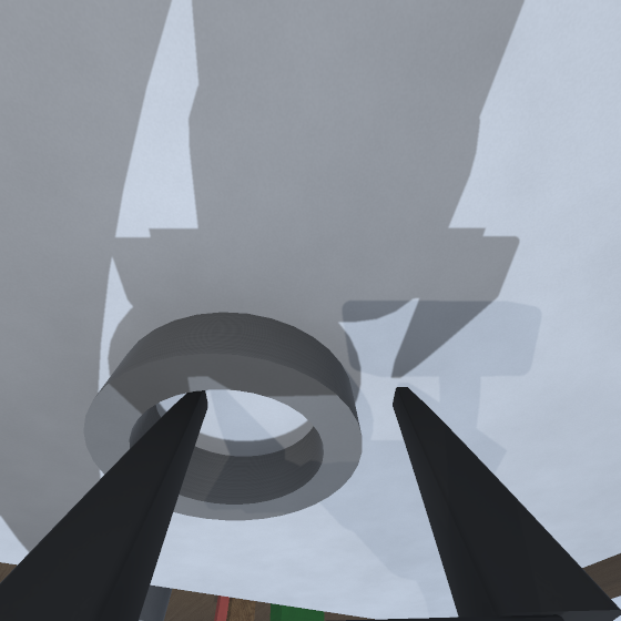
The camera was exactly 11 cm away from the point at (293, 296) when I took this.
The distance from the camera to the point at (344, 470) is 12.9 cm.
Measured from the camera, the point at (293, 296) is 11 cm away.
